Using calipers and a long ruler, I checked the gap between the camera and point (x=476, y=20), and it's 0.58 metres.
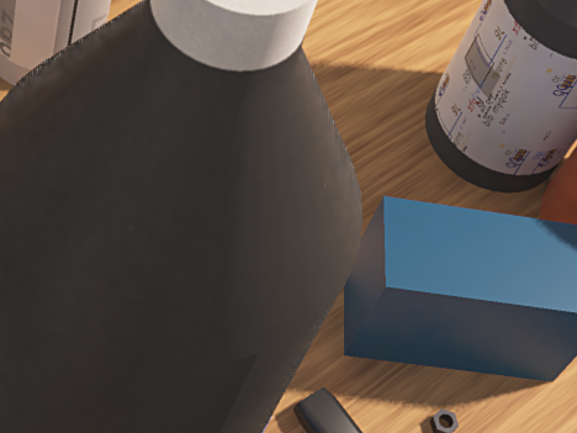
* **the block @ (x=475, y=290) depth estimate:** 0.52 metres.
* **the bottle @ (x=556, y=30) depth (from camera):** 0.54 metres.
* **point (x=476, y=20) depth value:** 0.58 metres.
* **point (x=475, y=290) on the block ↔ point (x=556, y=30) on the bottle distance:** 0.1 metres.
